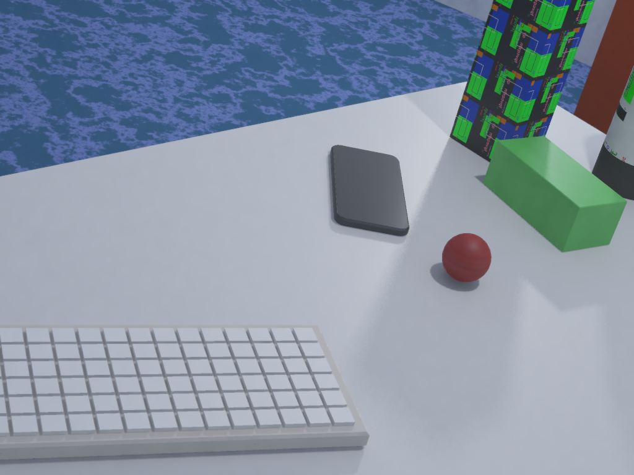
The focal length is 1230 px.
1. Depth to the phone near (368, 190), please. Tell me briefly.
Depth: 1216 millimeters.
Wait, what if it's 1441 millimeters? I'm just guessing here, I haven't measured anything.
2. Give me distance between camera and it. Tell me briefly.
Depth: 1216 millimeters.
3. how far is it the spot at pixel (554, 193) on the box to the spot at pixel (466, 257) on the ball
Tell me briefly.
Around 166 millimeters, point to point.
